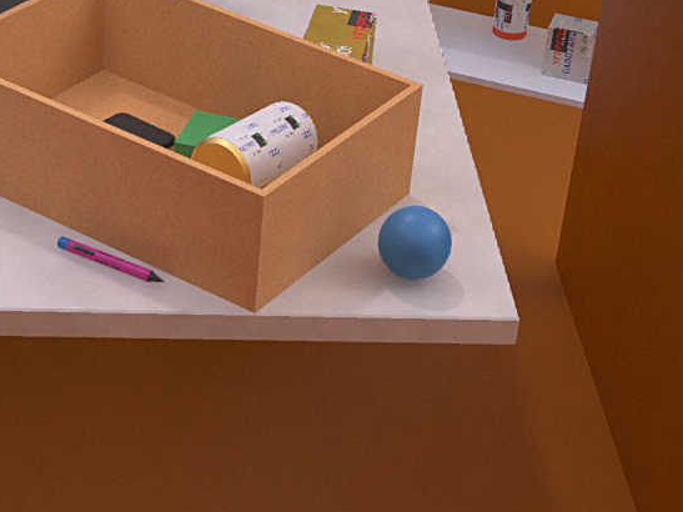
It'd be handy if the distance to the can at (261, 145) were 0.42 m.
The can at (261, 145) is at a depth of 1.72 m.
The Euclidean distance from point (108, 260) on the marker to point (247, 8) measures 0.55 m.
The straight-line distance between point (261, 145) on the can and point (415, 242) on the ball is 0.17 m.
